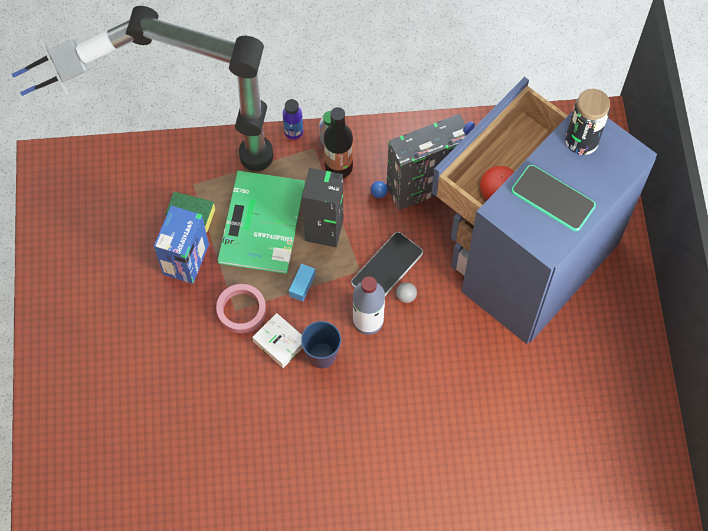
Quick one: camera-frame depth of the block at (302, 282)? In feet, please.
That's 9.4 ft.
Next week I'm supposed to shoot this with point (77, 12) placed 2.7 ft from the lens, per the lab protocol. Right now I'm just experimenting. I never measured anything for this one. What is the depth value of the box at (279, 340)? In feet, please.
I'd say 9.2 ft.
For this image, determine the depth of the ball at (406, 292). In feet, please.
Maybe 9.3 ft.
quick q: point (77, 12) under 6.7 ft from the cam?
No.
